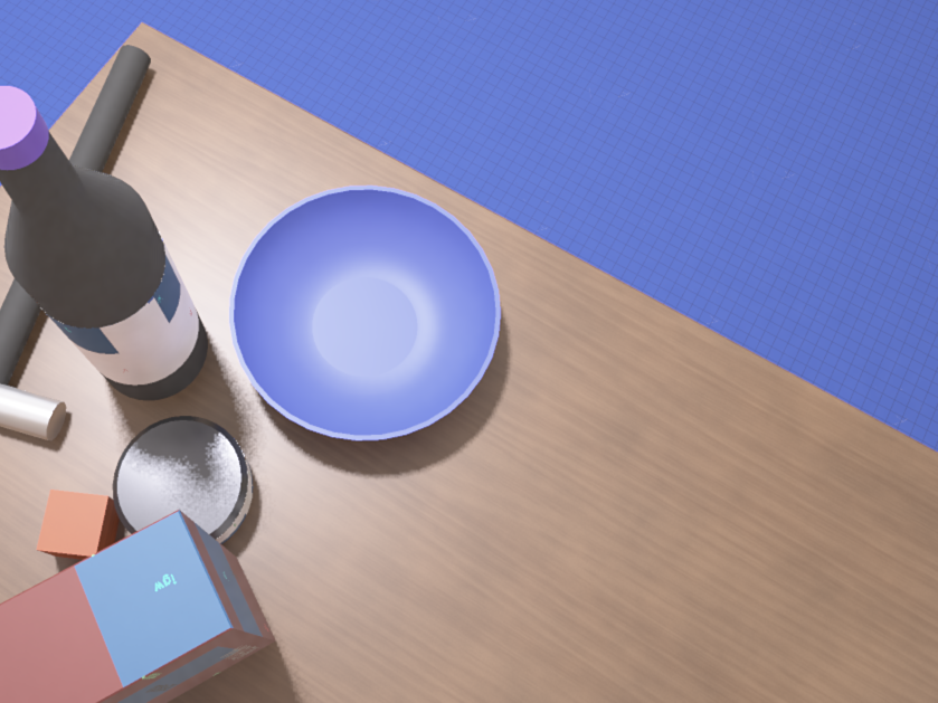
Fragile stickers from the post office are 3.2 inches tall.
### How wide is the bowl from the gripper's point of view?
7 inches

